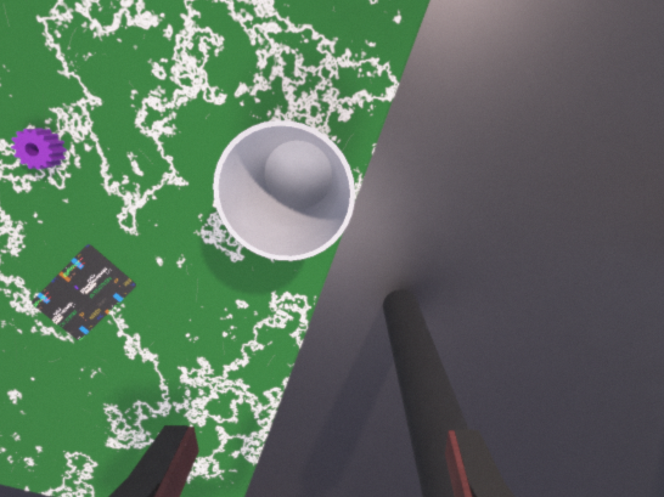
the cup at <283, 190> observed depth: 34 cm
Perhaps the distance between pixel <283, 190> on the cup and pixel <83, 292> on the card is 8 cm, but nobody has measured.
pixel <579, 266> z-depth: 100 cm
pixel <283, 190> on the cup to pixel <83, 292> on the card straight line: 21 cm
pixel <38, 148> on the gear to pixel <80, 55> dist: 8 cm
